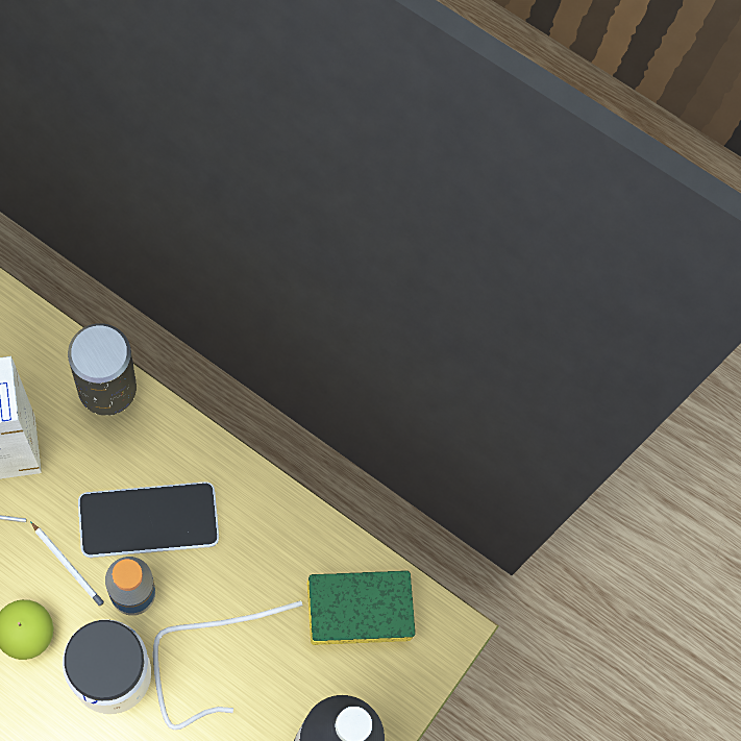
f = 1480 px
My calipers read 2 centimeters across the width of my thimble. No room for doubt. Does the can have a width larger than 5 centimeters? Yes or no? yes
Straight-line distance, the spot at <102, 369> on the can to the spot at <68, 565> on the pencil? around 22 centimeters
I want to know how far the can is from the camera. around 153 centimeters
